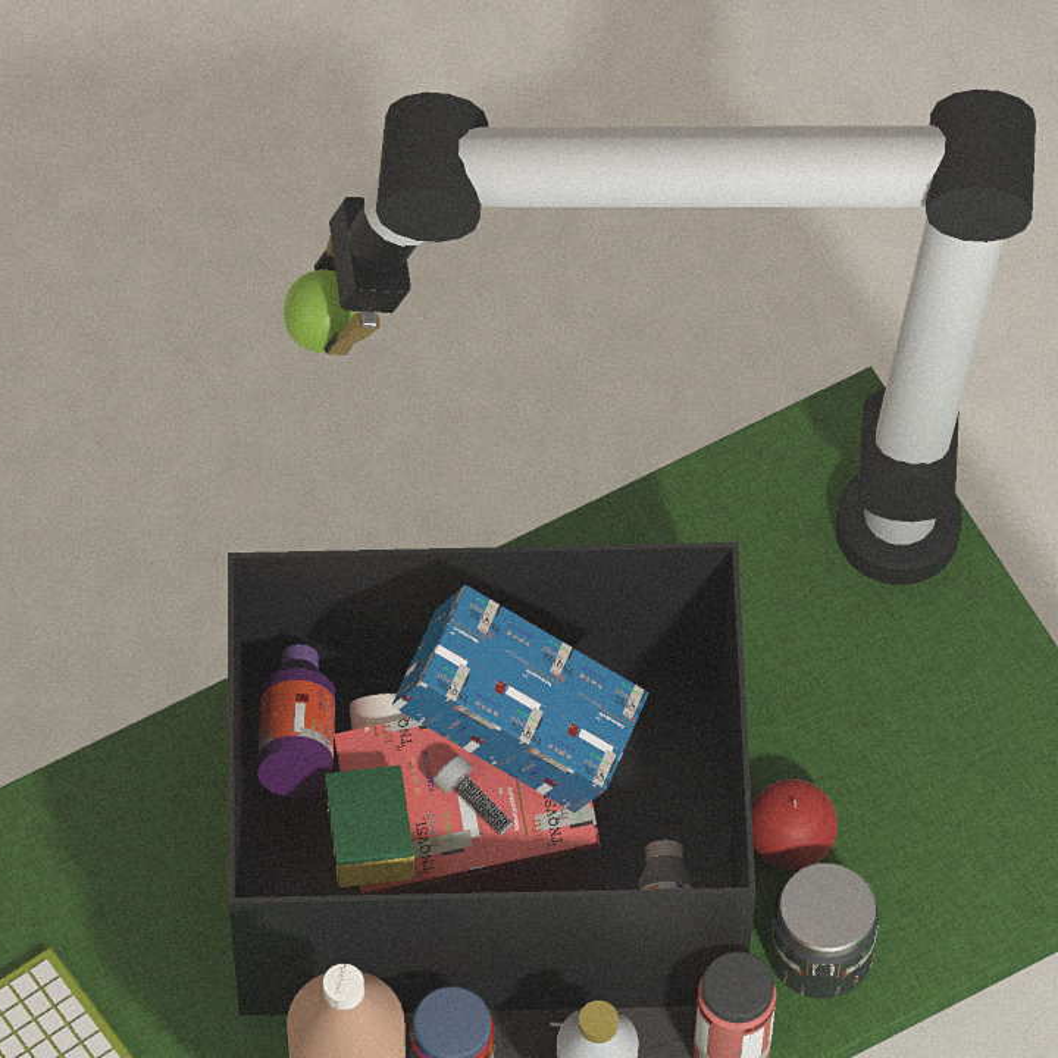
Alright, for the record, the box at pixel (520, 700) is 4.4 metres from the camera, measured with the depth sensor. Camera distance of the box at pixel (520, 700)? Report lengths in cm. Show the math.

Distance = 440.0 cm (your figure)
So the depth is 440.0 cm.
